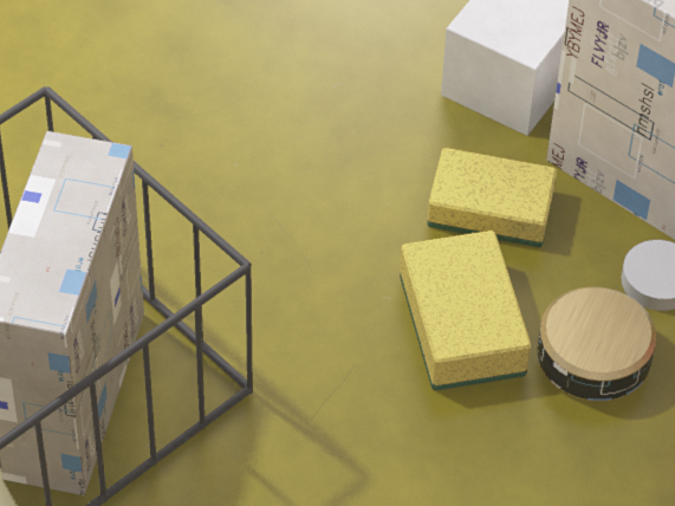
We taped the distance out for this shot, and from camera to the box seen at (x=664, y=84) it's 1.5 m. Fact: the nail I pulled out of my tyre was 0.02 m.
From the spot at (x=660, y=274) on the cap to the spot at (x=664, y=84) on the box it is 0.13 m.
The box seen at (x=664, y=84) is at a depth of 1.5 m.
